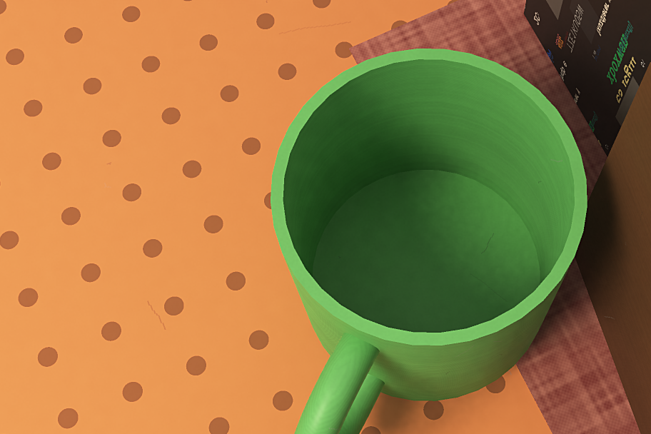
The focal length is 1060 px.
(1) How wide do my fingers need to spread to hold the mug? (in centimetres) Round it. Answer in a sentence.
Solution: The physical width of the mug comes out to 7 cm.
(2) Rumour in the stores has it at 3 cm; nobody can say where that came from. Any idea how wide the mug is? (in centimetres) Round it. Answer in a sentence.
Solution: The mug measures 7 cm across.
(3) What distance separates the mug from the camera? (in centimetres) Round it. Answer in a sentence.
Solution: Seen from the camera, the mug lies at a depth of 33 cm.
